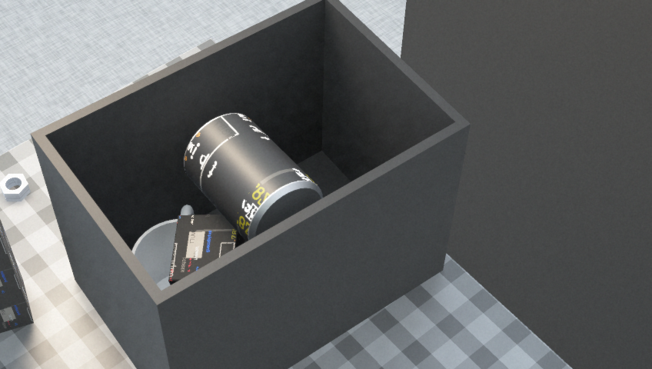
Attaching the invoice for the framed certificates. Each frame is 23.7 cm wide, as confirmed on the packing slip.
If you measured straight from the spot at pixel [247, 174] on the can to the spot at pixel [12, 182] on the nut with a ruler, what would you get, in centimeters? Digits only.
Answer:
35.7
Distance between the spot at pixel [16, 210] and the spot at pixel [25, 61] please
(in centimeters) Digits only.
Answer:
112.2
